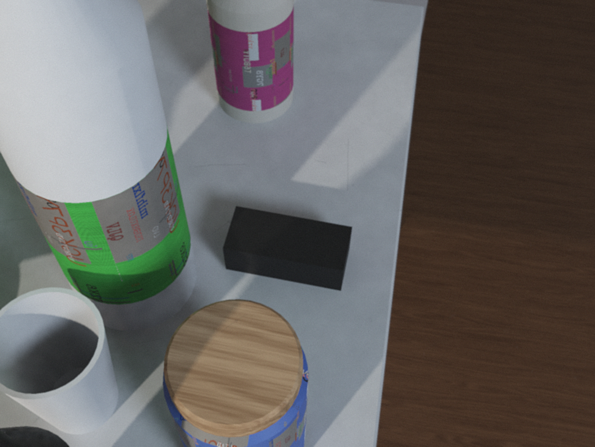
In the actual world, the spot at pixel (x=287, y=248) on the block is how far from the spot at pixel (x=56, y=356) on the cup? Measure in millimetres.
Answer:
169 mm
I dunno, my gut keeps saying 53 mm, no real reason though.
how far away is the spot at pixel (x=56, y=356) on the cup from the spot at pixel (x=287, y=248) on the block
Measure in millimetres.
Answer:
169 mm
